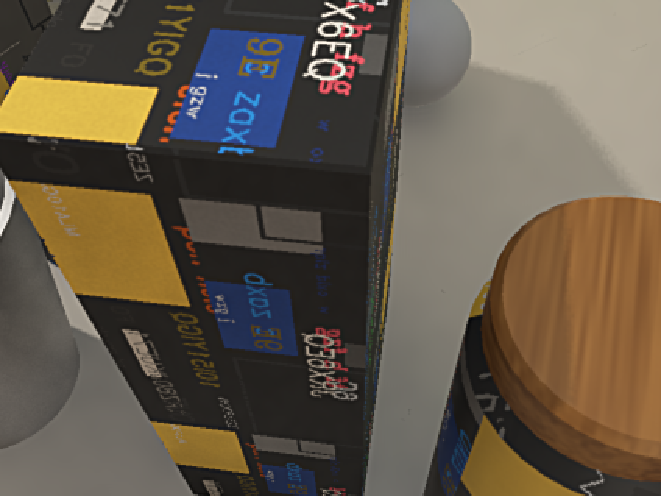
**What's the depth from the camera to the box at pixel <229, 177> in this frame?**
Roughly 113 mm from the viewpoint.

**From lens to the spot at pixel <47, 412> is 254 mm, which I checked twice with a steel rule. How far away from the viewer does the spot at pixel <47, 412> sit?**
Using the given value, 254 mm.

